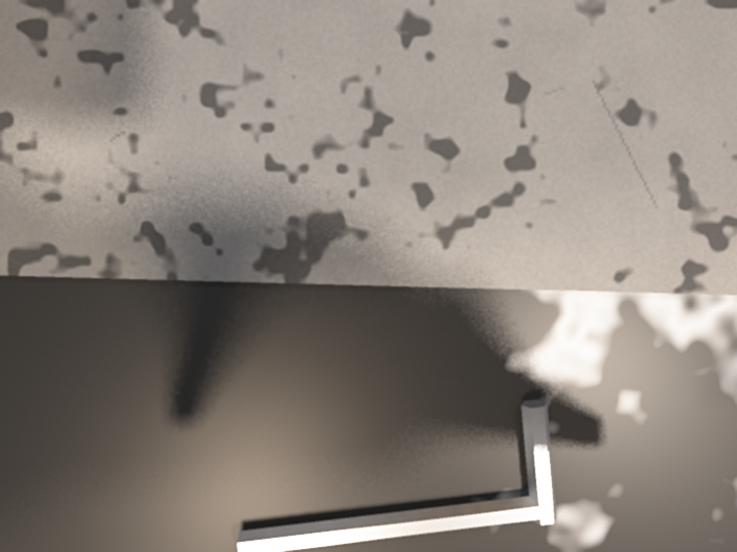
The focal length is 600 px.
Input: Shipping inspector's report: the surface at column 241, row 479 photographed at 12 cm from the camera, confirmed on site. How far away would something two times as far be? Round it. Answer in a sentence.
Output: That would be 24 cm.
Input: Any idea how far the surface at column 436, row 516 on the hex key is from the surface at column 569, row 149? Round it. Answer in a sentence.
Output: The Euclidean distance from the surface at column 436, row 516 on the hex key to the surface at column 569, row 149 measures 8 cm.
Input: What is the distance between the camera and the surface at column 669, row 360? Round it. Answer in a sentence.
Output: Measured from the camera, the surface at column 669, row 360 is 12 cm away.
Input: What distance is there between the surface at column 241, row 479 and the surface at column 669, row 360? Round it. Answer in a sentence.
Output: As the crow flies, the surface at column 241, row 479 to the surface at column 669, row 360 is 9 cm.
